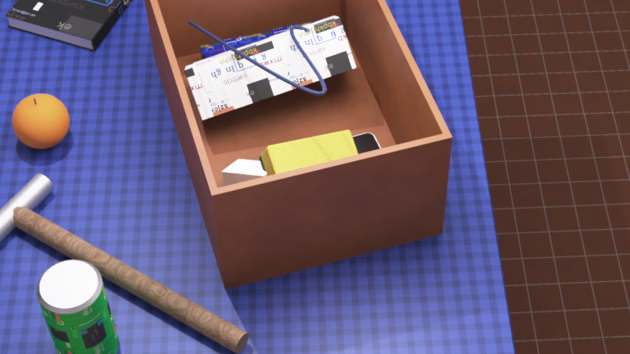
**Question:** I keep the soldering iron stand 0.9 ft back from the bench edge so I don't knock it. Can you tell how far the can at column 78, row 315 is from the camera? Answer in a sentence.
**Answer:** That's 4 ft.

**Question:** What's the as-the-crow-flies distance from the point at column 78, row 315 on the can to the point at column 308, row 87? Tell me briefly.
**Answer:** 1.6 ft or so.

